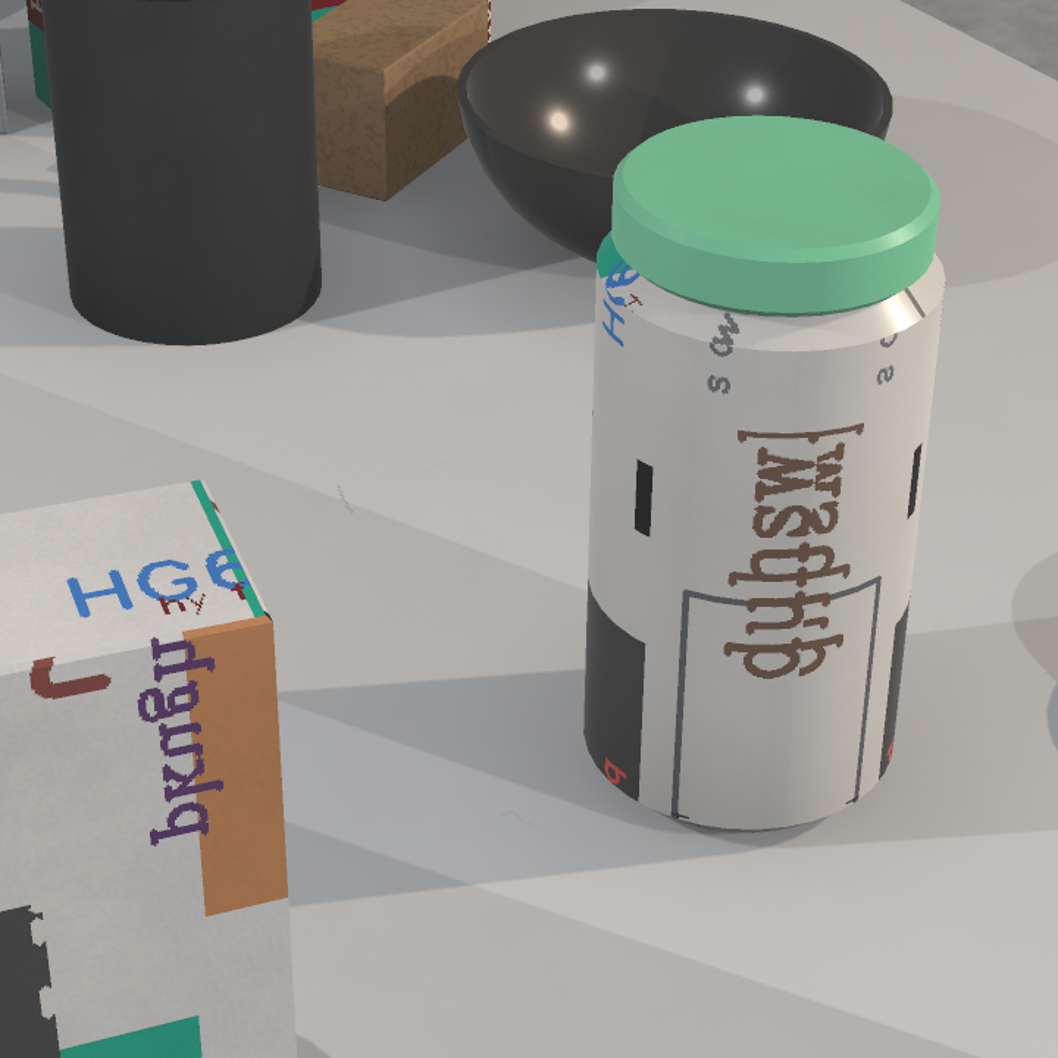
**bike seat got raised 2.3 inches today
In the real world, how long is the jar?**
It measures roughly 6.2 inches.

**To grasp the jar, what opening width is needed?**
Maybe 2.8 inches.

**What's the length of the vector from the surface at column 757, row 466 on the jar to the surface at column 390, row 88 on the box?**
Roughly 13.7 inches.

